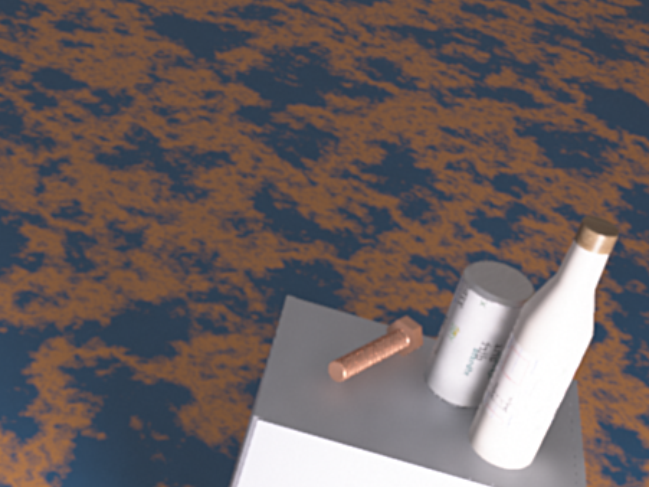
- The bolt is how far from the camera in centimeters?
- 109.2 cm
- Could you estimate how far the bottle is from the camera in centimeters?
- 97.4 cm
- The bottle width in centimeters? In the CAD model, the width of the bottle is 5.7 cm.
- 5.7 cm
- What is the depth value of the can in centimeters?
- 103.6 cm
